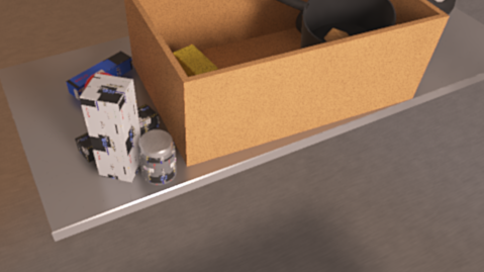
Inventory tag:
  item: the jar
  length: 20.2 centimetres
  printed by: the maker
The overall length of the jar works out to 20.2 centimetres.
